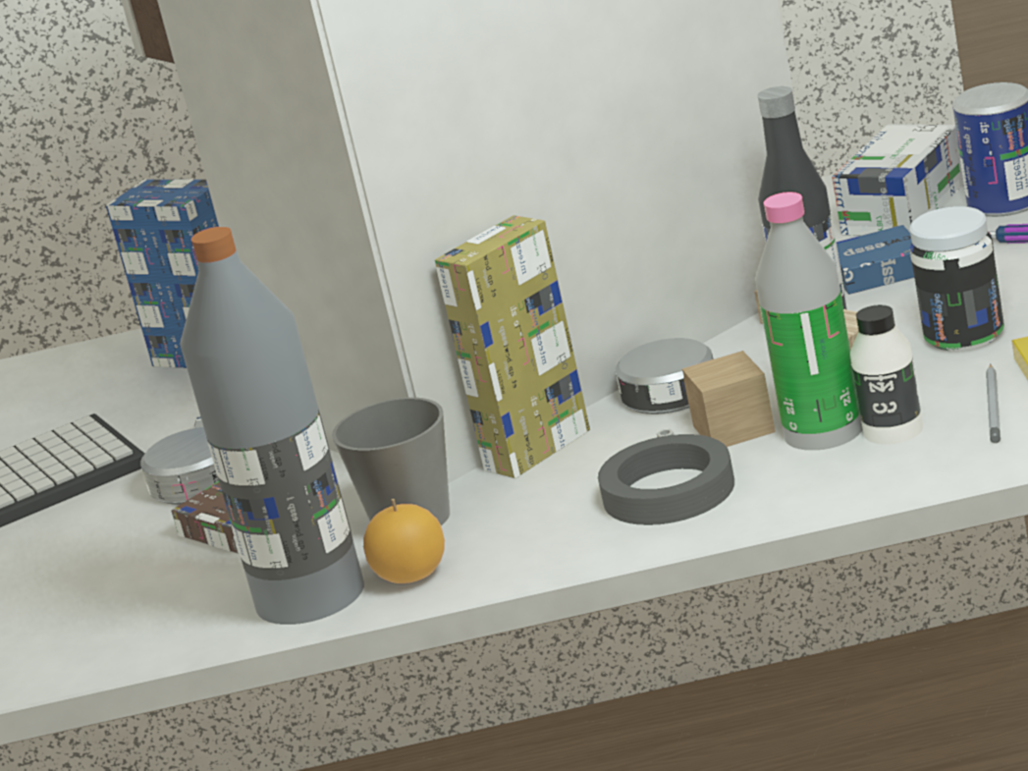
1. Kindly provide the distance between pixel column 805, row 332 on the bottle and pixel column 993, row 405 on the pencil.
0.6ft
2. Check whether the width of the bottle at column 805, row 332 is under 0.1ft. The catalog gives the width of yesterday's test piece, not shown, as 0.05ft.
no
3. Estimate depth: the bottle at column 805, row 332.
6.9ft
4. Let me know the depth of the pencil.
7ft
